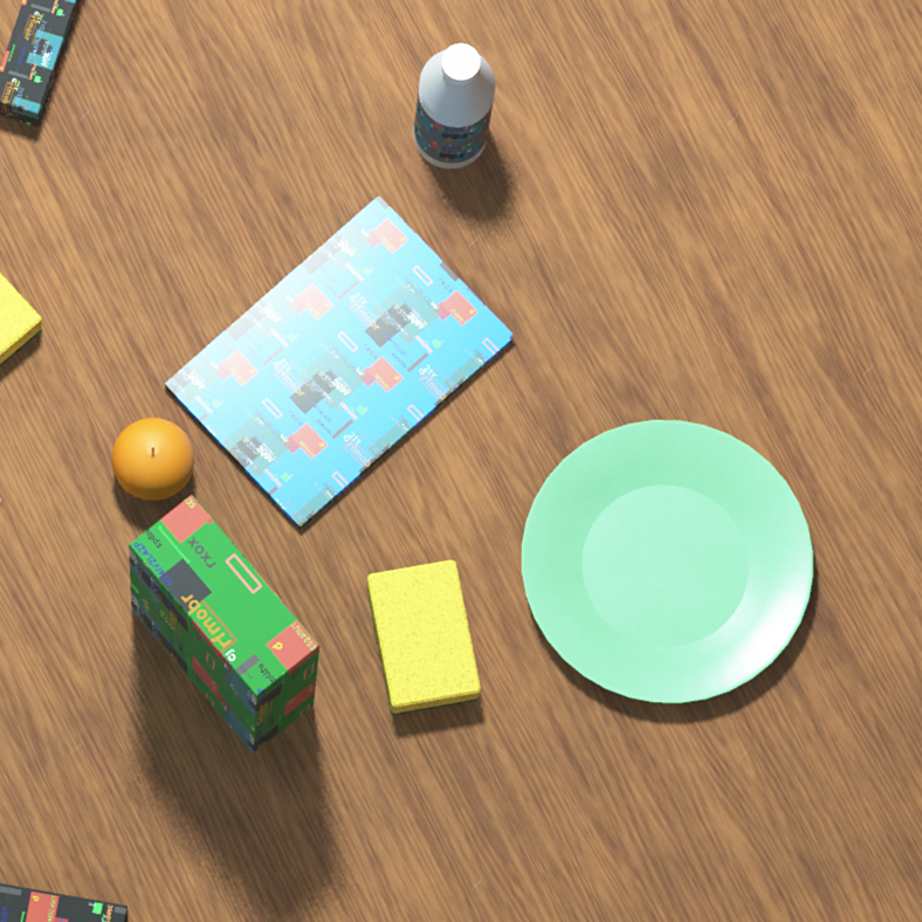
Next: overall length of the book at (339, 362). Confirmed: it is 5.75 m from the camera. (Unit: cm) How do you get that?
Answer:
Depth = 575.0 cm (given)
Edges: (232, 457), (446, 266)
Span in the image = sqrt((446 - 232)**2 + (457 - 266)**2) = 287 px
Focal length ~ 5520 px
Real span = depth * span in the image / focal length = 575.0 * 287 / 5520 = 29.9 cm
